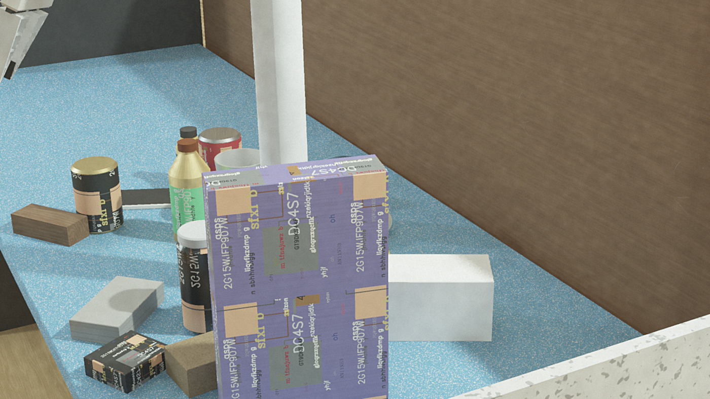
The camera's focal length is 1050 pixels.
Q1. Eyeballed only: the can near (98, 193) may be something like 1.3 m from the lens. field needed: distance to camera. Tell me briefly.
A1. The depth at the can near (98, 193) is 1.67 m.

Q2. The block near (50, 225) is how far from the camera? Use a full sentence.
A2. The block near (50, 225) has a depth from the camera of 1.66 m.

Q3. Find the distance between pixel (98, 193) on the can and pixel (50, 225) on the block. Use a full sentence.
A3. The 3D distance between pixel (98, 193) on the can and pixel (50, 225) on the block comes to 0.09 m.

